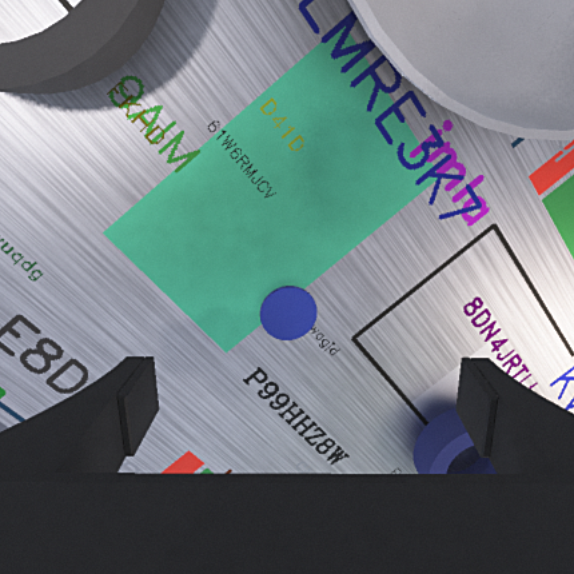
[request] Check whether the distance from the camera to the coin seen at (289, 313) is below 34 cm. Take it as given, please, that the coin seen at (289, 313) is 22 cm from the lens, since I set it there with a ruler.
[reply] yes
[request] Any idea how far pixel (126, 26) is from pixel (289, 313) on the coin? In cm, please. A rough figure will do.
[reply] 12 cm
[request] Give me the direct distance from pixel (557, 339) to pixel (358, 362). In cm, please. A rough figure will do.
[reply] 10 cm
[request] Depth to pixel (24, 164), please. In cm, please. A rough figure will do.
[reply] 19 cm
